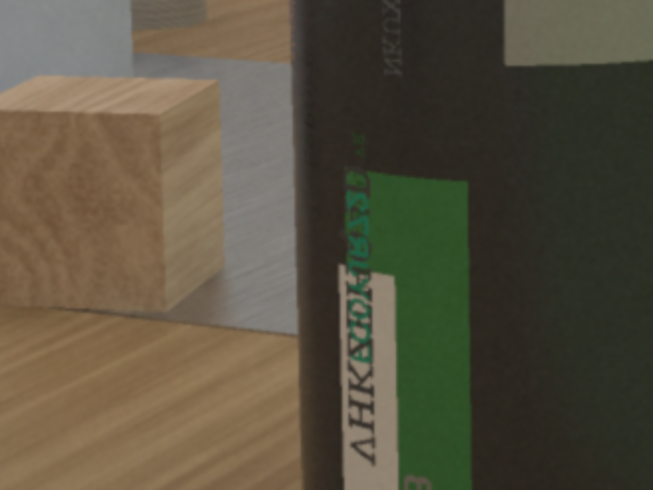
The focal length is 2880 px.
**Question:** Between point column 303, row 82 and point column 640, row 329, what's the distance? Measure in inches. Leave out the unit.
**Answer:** 2.8

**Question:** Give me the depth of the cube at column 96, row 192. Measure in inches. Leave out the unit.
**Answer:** 26.6

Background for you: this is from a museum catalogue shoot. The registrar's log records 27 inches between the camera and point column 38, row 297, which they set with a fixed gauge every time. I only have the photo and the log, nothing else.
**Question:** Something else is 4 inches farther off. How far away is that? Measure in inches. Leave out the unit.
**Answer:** 31

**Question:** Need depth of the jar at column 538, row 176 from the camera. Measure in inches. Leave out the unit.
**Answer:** 18.1

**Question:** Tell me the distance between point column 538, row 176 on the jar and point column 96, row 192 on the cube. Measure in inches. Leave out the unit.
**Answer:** 9.2

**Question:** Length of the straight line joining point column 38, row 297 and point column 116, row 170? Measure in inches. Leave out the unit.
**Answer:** 1.5

